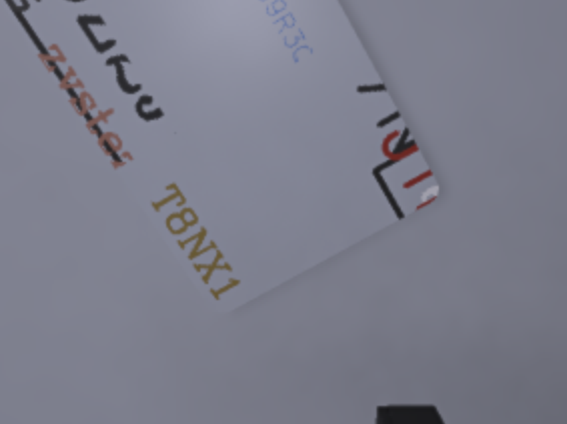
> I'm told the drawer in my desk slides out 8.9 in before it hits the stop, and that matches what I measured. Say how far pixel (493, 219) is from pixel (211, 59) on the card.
About 2.6 in.
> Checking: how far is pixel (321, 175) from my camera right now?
About 5.3 in.
